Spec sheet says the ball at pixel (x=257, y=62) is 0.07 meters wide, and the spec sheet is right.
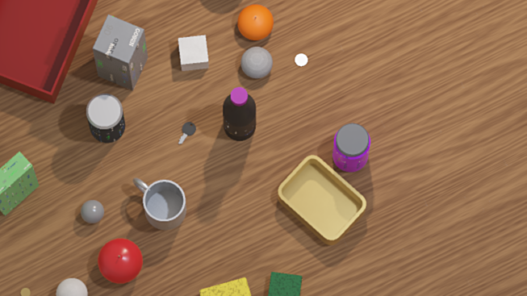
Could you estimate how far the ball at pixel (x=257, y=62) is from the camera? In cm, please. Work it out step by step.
Actual size ~ 7.0 cm (from the question)
Edges: (241, 62), (272, 62)
Size in pixels = 272 - 241 = 31 px
Focal length ~ 3000 px
Distance = focal length * actual size / size in pixels = 3000 * 7.0 / 31 = 677.4 cm
